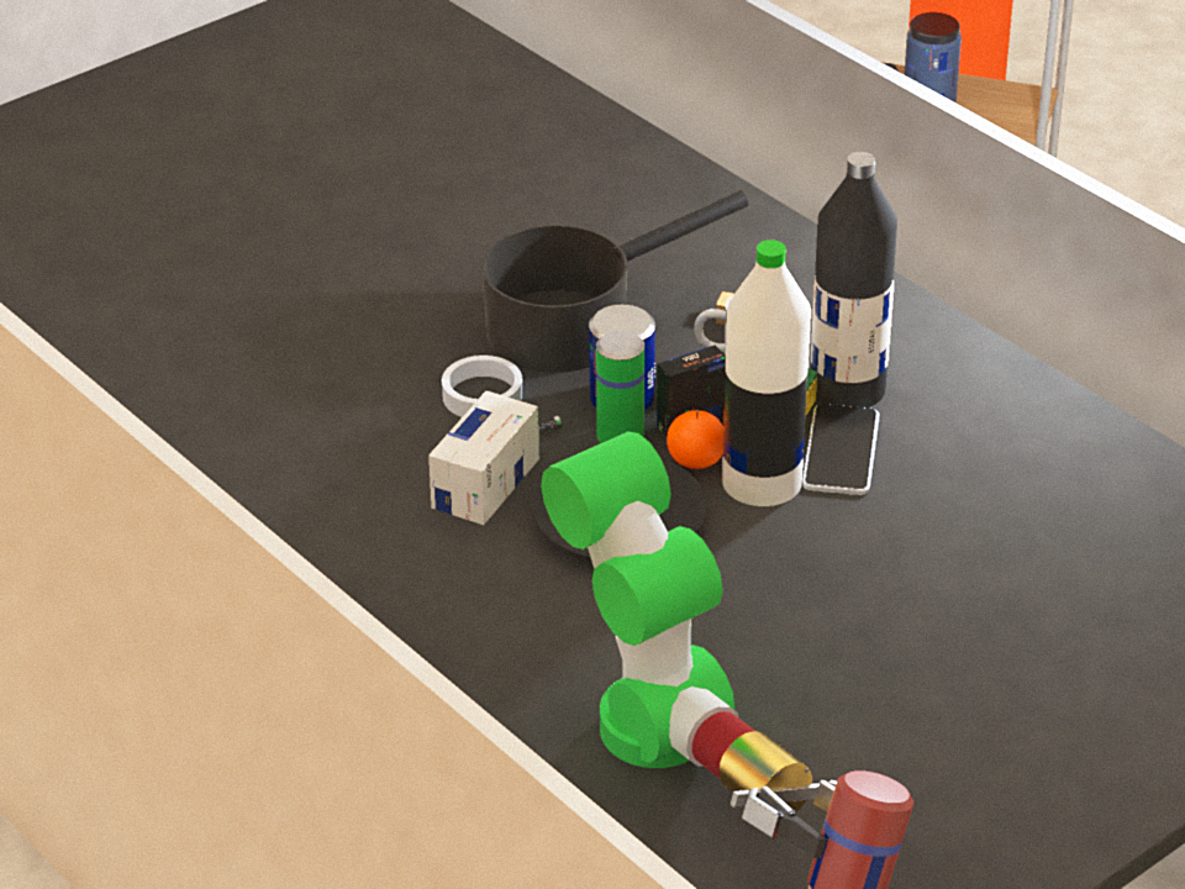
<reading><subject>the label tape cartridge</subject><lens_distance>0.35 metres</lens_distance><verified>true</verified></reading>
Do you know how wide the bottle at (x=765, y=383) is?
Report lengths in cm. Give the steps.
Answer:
Distance from the camera ≈ 305.0 cm
Edges: (726, 371), (806, 374)
Apparent size = sqrt((806 - 726)^2 + (374 - 371)^2) = 80 px
Focal length ≈ 2860 px
Physical size = distance from the camera * apparent size / focal length = 305.0 * 80 / 2860 = 8.5 cm
